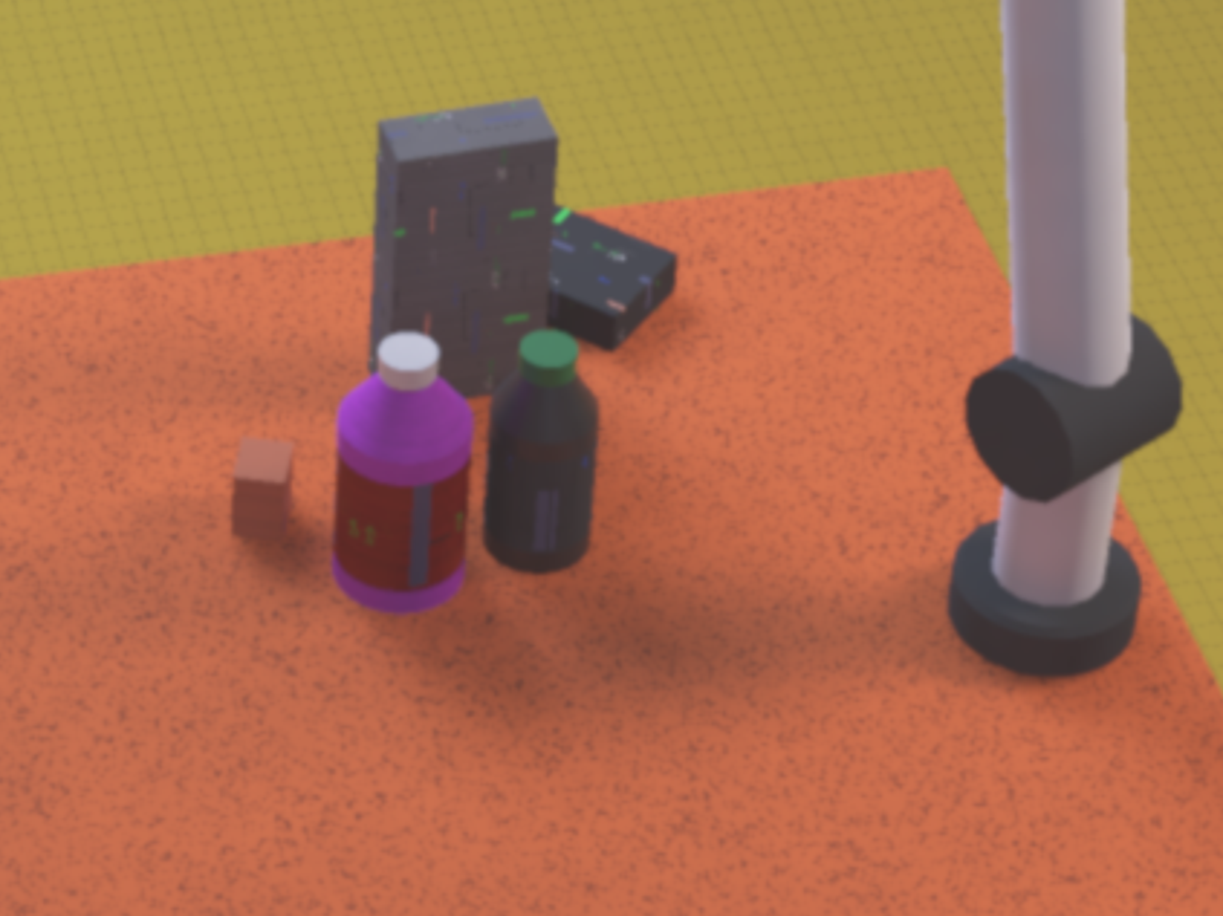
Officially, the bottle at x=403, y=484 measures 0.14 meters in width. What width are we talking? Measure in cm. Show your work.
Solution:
Physical span = 14.0 cm (from the question)
No estimate is needed, so the answer is 14.0 cm.
